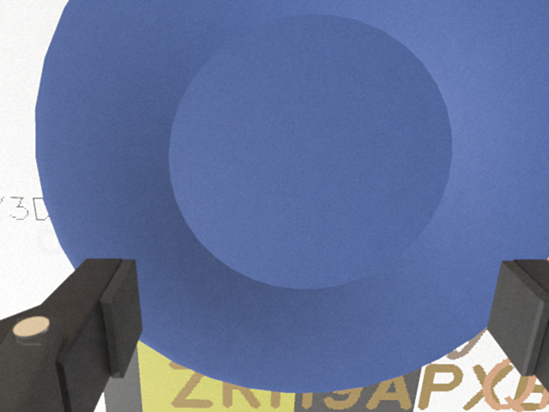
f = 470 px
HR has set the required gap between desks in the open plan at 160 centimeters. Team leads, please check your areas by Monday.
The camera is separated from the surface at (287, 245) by 16.3 centimeters.
